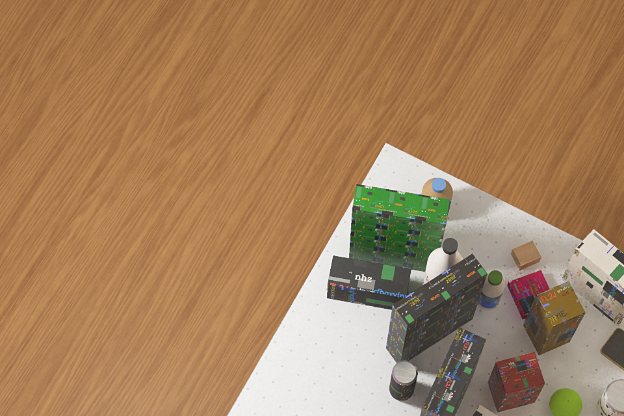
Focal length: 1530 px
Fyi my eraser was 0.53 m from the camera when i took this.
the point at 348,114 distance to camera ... 4.44 m.
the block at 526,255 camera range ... 3.33 m.
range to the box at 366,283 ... 3.24 m.
